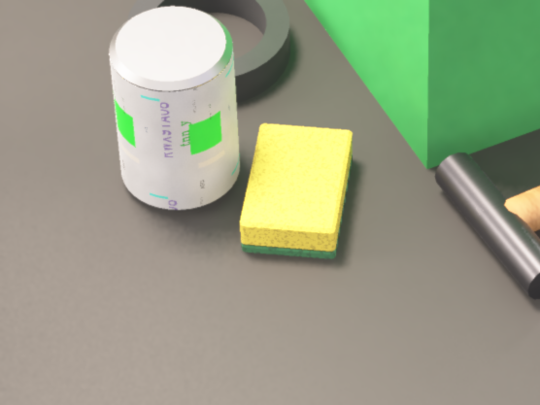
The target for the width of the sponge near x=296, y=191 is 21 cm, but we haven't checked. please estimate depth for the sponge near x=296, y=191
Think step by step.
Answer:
Actual size: about 6.0 cm
Edges: (249, 182), (344, 199)
Size in pixels = sqrt((344 - 249)^2 + (199 - 182)^2) = 97 px
Focal length: about 2770 px
Distance from the camera = focal length * actual size / size in pixels = 2770 * 6.0 / 97 = 171.3 cm
